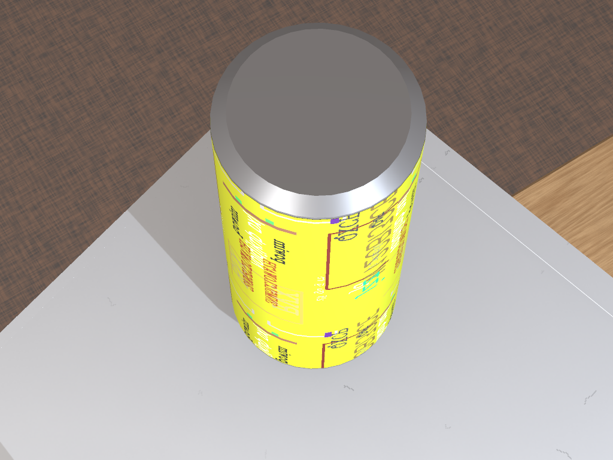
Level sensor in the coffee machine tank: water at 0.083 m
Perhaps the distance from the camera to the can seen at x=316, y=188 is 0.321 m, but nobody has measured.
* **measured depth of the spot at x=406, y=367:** 0.478 m
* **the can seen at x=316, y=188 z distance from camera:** 0.355 m
